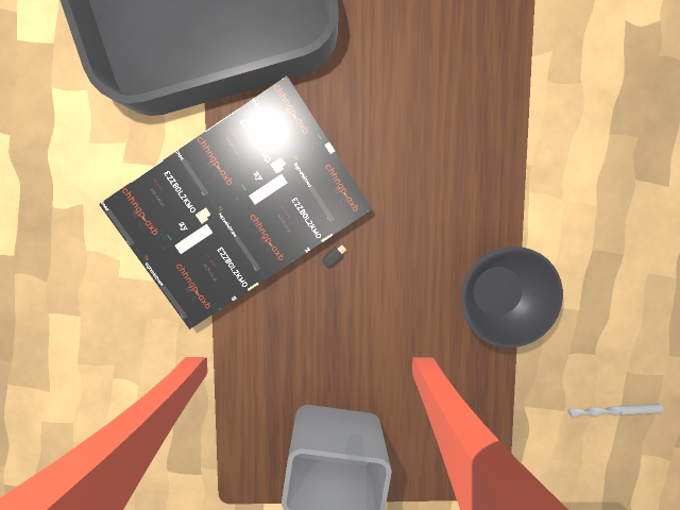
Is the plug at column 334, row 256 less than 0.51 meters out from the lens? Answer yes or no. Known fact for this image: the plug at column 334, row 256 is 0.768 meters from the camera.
No.
